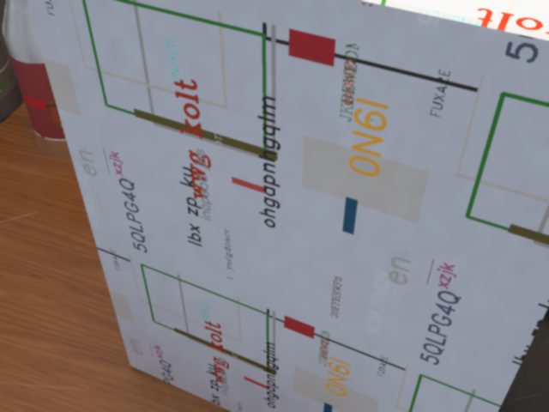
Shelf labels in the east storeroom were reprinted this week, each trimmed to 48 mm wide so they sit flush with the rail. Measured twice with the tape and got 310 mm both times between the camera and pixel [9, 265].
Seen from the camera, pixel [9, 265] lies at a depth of 310 mm.
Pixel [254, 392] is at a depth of 236 mm.
